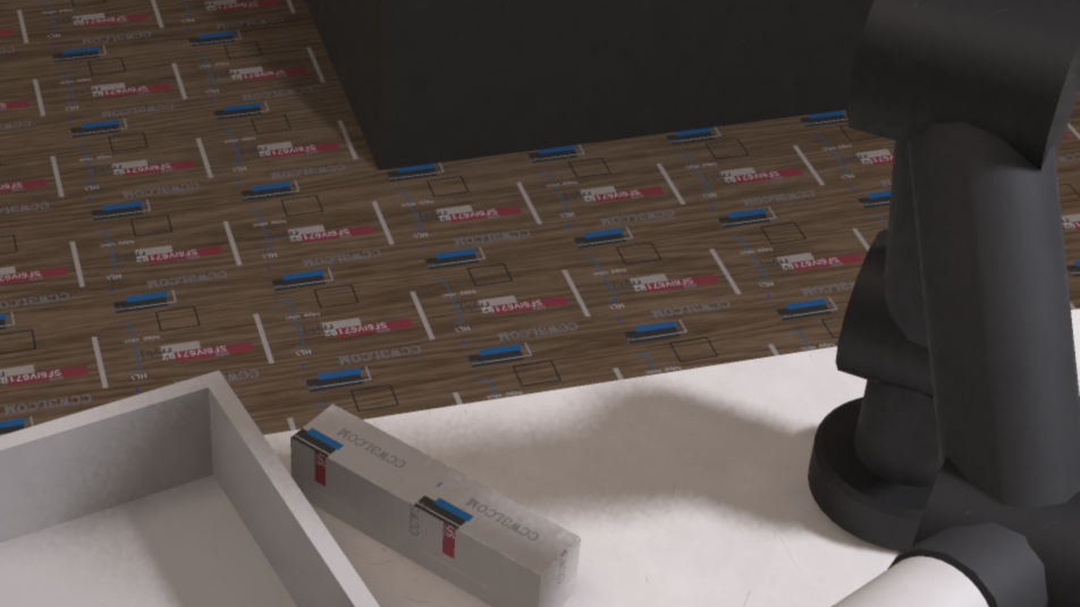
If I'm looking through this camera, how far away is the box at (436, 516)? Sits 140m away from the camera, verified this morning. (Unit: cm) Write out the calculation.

140m can't be right, so I'll go by the picture.
Physical size ≈ 6.0 cm
Endpoints: (408, 557), (457, 471)
Size in pixels = √((457 − 408)² + (557 − 471)²) = 99 px
Focal length ≈ 2070 px
Depth = focal length × physical size ÷ size in pixels = 2070 × 6.0 ÷ 99 = 125.5 cm
